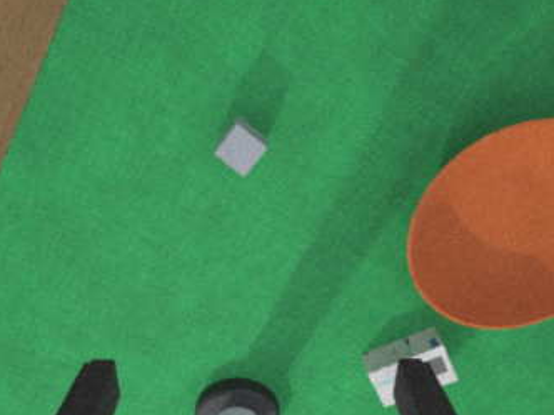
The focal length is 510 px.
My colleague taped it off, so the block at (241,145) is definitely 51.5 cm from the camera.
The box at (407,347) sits 63.4 cm from the camera.
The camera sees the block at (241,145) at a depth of 51.5 cm.
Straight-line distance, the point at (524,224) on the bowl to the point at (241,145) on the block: 34.1 cm.
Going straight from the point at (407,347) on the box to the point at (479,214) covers 18.7 cm.
